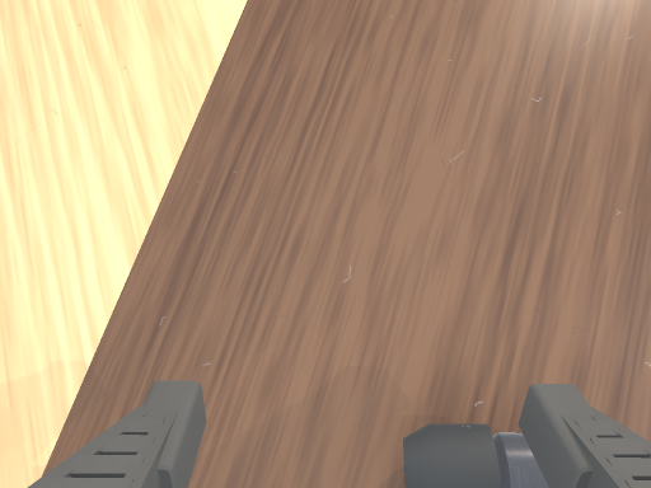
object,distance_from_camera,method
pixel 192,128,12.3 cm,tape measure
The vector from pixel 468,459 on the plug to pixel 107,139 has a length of 12.2 cm.
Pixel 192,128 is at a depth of 12.3 cm.
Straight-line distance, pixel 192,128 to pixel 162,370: 6.5 cm.
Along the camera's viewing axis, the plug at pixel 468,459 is 7.8 cm out.
